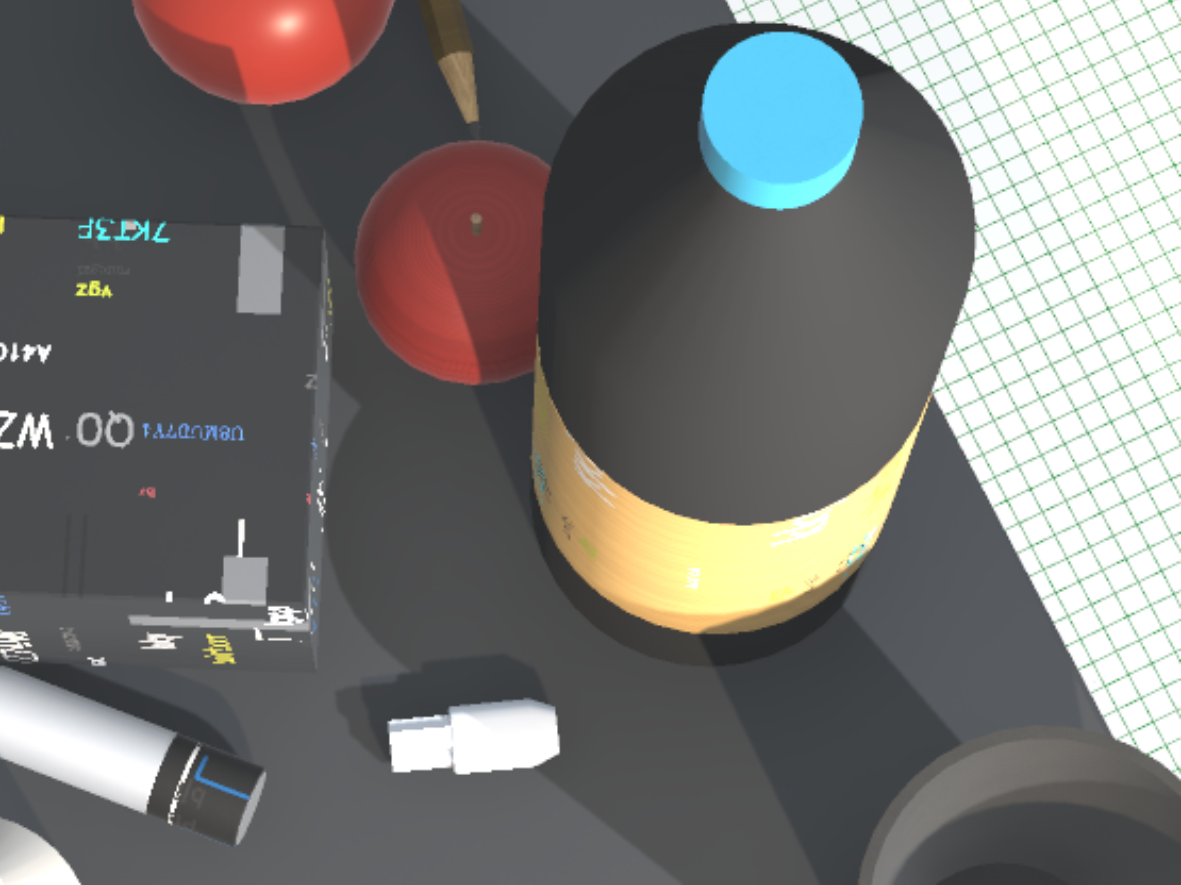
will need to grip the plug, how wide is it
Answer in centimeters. The plug: about 1.6cm.
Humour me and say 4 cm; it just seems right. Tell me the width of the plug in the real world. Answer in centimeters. That'd be about 1.6cm.
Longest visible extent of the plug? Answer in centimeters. It comes to about 4cm.
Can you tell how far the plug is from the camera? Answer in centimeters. 116.7cm or so.
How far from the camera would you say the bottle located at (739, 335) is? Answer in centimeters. Roughly 93.7cm from the viewpoint.
